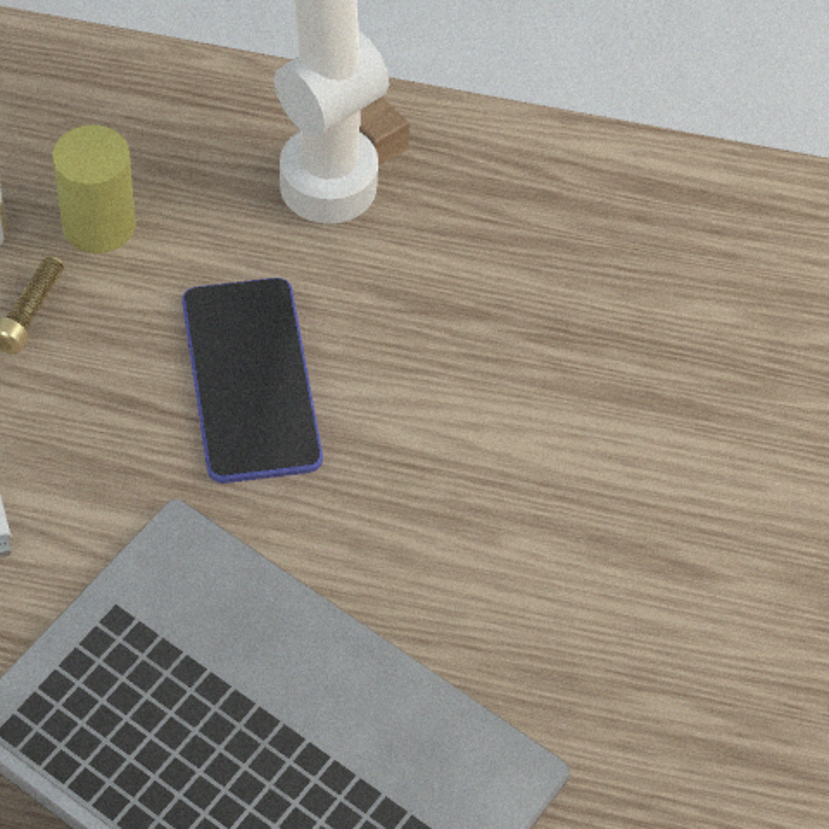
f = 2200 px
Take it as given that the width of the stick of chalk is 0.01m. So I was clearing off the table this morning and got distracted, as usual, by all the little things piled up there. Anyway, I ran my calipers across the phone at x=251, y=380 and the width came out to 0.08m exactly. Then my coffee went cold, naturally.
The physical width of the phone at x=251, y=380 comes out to 0.08m.
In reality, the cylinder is 0.05m wide.
